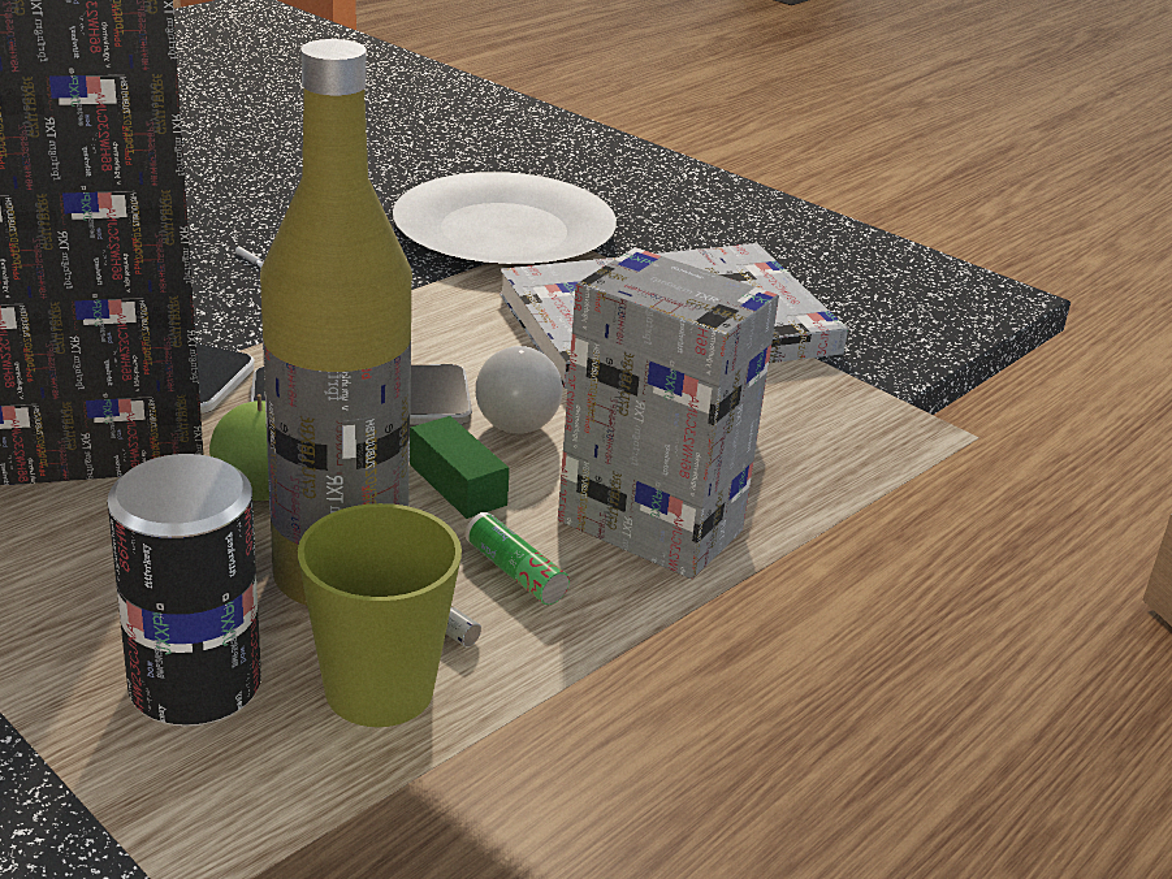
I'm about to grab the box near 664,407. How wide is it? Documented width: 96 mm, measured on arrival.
96 mm.
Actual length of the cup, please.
95 mm.
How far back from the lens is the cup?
630 mm.
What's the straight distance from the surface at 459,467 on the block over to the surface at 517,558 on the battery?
73 mm.
